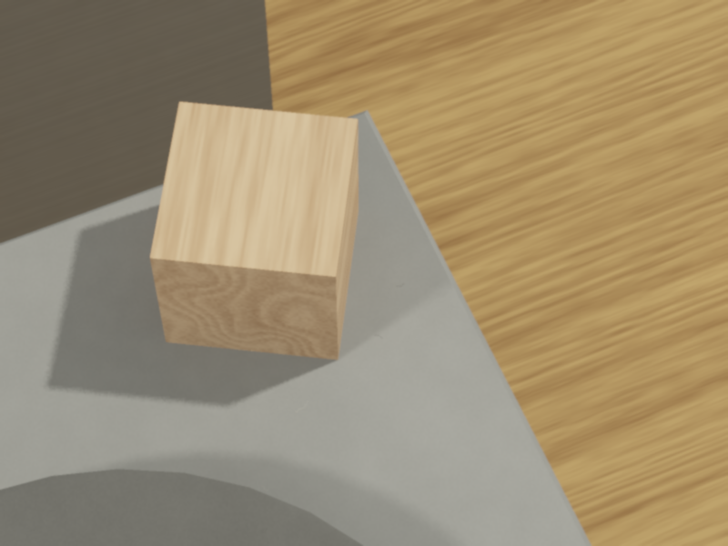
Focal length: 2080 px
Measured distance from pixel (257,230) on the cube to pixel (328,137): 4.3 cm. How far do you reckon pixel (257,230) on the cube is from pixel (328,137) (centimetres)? 4.3 cm
